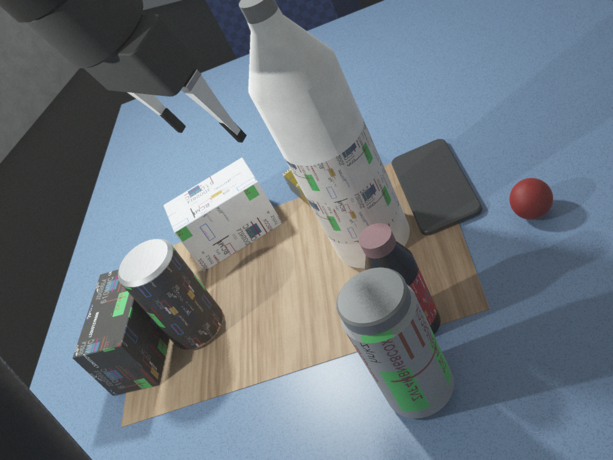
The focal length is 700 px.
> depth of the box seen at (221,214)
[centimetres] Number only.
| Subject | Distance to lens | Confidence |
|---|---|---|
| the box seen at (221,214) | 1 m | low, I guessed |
83.9
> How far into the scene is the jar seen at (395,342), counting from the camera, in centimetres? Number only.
53.8
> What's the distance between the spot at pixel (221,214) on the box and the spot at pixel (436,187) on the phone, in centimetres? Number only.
25.5
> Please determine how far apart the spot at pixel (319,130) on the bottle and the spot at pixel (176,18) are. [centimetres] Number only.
323.6
